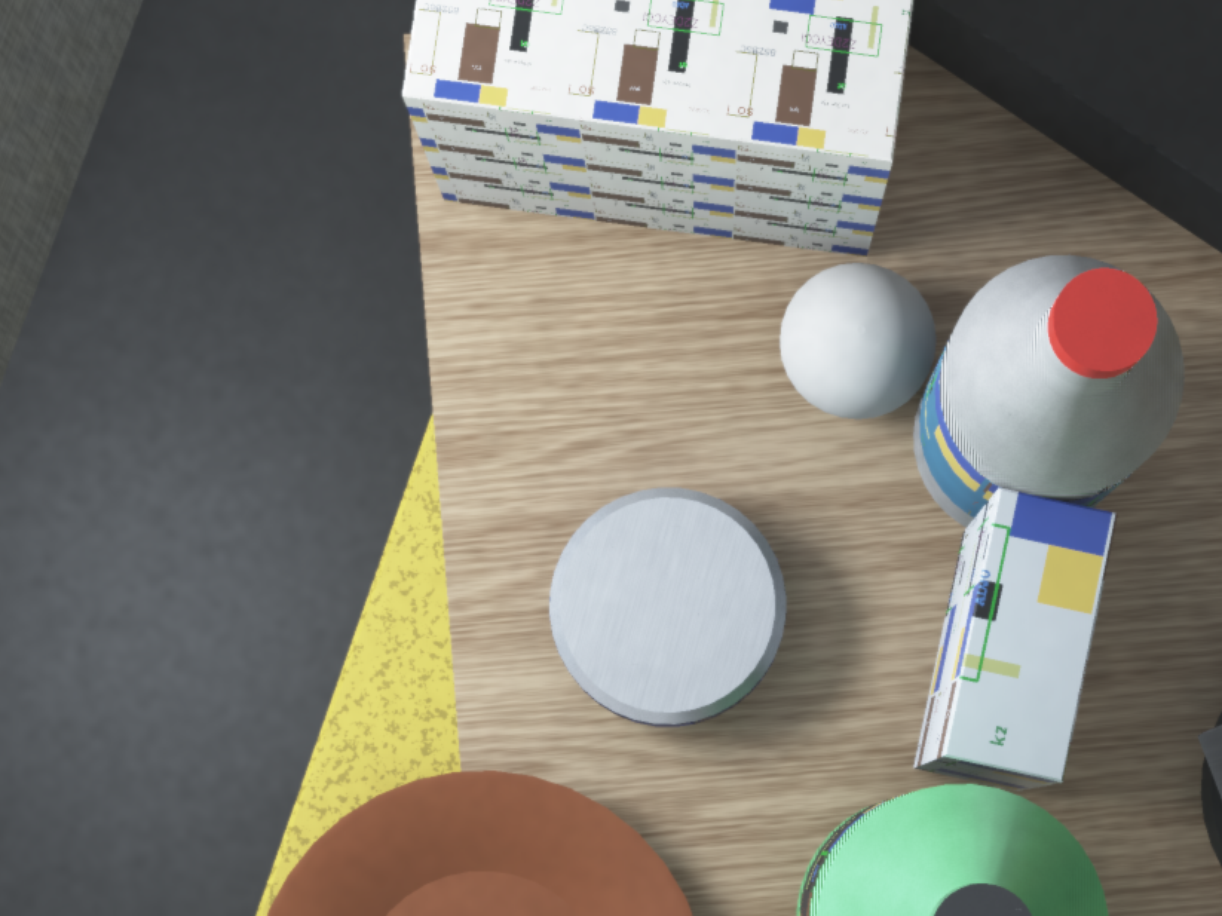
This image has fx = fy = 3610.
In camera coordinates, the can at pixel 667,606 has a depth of 1290 mm.
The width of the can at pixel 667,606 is 85 mm.
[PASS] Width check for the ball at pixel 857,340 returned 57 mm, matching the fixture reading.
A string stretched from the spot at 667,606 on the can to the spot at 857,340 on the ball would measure 119 mm.
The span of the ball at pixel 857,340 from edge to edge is 57 mm.
